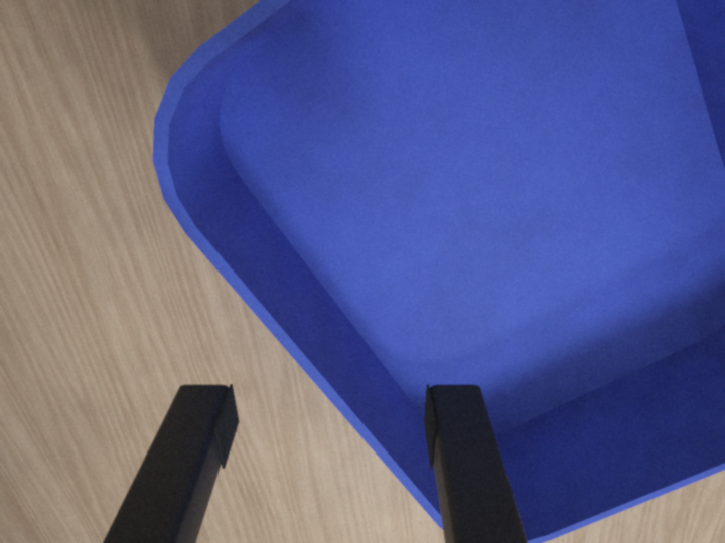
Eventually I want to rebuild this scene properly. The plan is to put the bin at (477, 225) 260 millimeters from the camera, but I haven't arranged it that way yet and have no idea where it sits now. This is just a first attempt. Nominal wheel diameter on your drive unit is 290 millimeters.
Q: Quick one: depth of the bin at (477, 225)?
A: Approximately 221 millimeters.
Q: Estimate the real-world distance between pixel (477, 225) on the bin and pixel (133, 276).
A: Approximately 164 millimeters.
